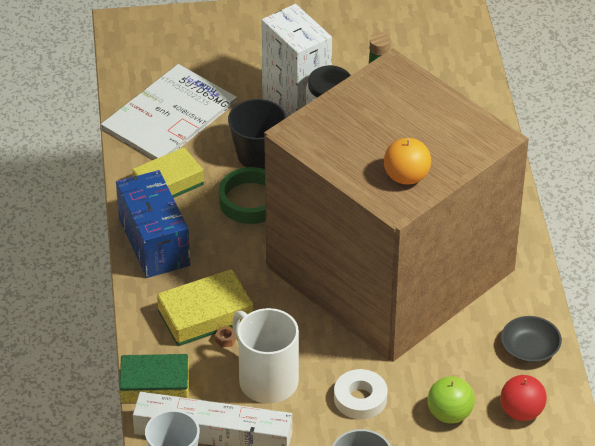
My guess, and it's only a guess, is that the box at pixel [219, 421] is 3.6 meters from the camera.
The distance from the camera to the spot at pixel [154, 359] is 2.92 meters.
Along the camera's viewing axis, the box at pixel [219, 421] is 2.83 meters out.
